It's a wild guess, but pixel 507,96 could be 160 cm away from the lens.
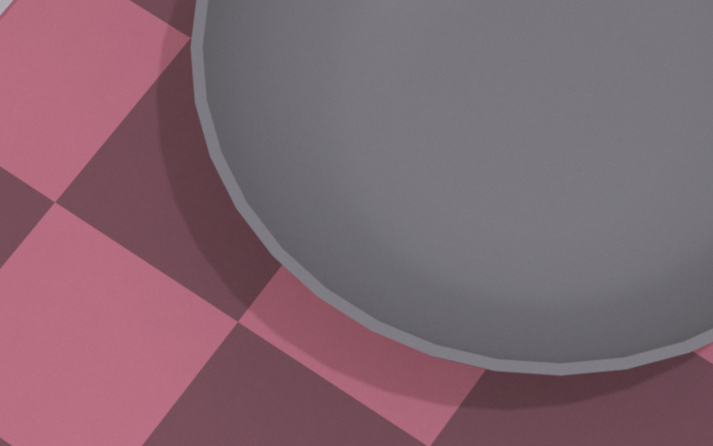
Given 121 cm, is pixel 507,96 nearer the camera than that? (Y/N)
Y

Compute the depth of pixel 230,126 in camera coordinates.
65 cm

